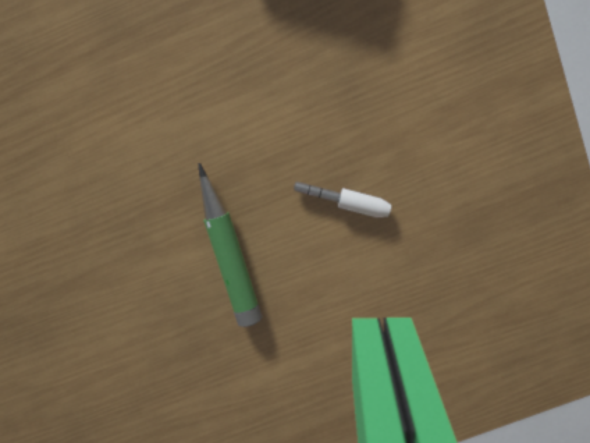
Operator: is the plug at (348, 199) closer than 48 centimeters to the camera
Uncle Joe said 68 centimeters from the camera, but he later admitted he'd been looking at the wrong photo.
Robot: Yes.
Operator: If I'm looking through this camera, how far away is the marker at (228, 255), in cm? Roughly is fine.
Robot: 34
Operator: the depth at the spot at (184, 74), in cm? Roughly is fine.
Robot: 33
